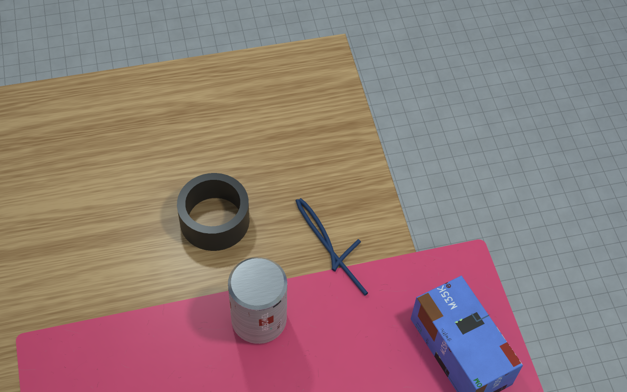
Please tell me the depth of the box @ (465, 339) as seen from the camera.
around 121.6 centimetres
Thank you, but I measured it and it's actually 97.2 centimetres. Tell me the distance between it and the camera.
97.2 centimetres
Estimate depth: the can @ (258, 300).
around 95.1 centimetres
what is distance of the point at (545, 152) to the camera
around 188.3 centimetres
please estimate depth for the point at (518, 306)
around 170.3 centimetres
